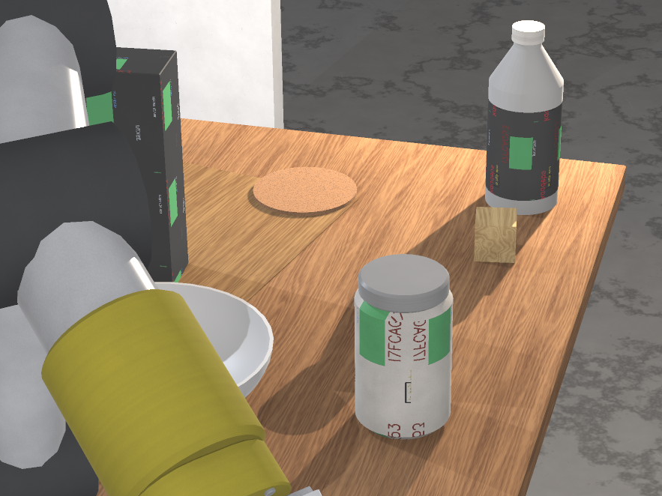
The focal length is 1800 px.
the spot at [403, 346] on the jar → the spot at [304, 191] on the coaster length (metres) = 0.443
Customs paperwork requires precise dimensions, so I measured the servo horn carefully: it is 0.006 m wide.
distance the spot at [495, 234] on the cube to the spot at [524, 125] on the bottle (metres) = 0.118
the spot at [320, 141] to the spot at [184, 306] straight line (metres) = 1.066
